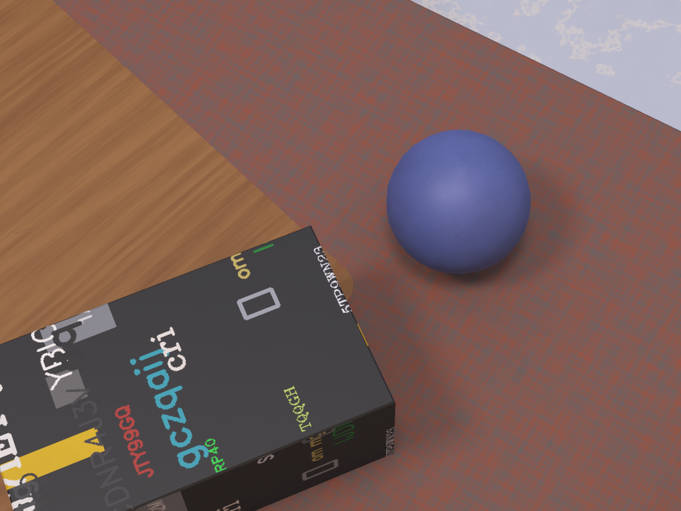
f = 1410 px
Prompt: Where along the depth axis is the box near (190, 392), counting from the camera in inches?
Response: 22.9 inches

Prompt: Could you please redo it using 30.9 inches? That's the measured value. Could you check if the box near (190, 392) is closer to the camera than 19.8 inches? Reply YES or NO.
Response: NO

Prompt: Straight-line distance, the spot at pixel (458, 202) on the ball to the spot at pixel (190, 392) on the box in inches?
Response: 7.7 inches

